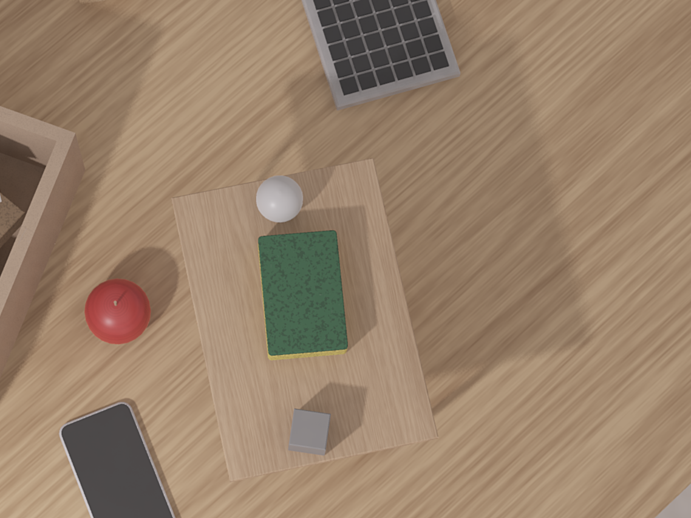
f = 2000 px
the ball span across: 4cm
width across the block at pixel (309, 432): 3cm
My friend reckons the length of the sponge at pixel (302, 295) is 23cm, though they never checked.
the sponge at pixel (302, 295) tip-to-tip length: 11cm
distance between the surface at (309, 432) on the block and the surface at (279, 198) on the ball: 21cm
